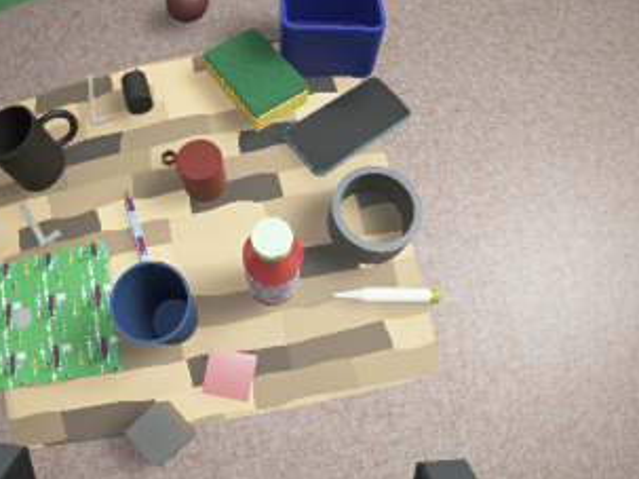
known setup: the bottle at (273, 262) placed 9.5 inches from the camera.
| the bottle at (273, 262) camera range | 9.5 inches |
